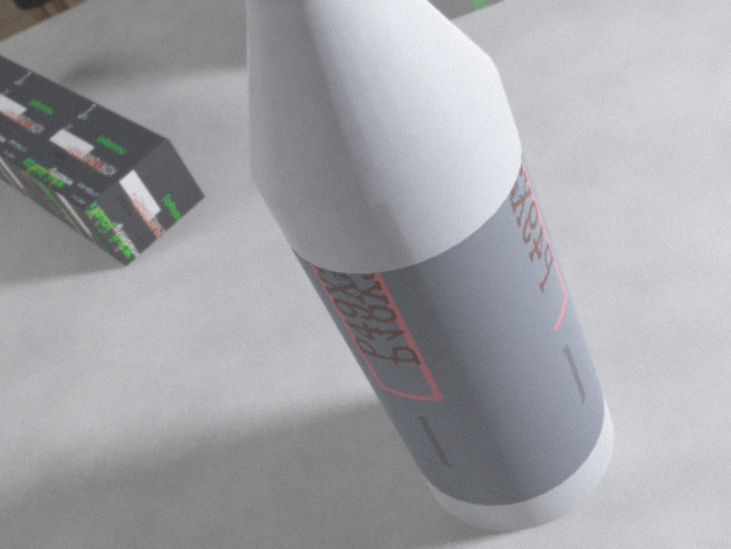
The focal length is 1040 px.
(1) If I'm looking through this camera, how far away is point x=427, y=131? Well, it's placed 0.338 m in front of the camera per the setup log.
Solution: No need to estimate: it's 0.338 m.
